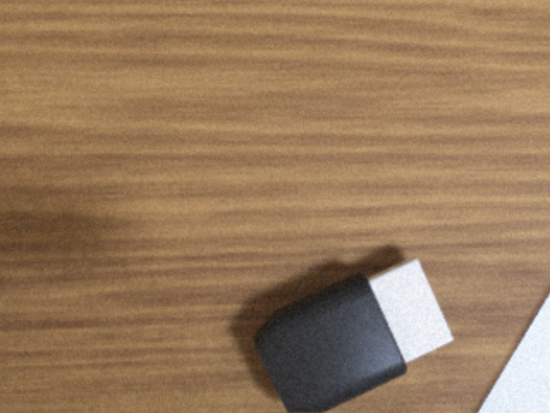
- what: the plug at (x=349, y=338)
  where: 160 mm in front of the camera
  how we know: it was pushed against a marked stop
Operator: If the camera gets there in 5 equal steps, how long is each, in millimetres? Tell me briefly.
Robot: It works out to 32 mm.
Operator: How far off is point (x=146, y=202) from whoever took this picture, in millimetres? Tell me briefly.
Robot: In camera coordinates, point (x=146, y=202) has a depth of 169 mm.
